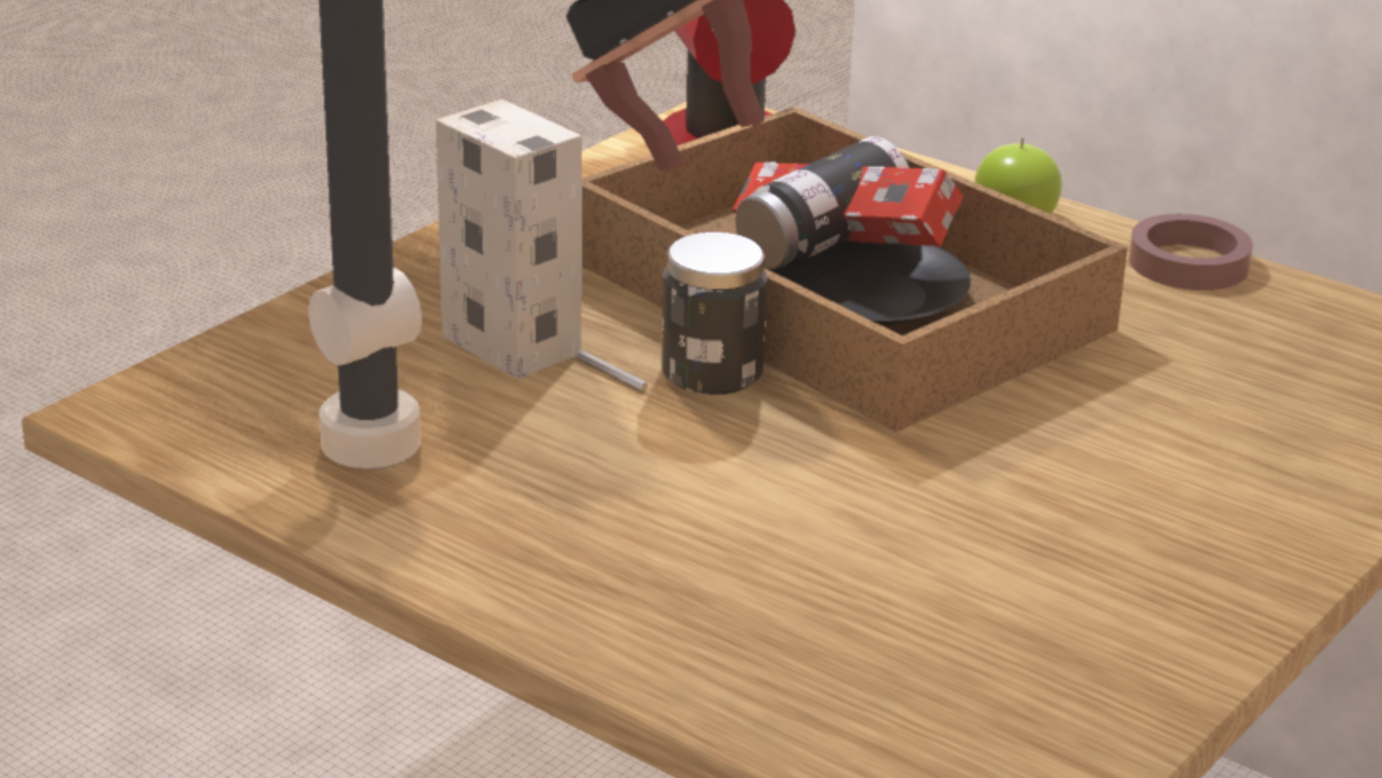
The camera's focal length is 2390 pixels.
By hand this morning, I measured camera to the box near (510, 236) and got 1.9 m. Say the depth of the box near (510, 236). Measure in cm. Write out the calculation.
Distance: about 190.0 cm (as stated)
So the depth is 190.0 cm.
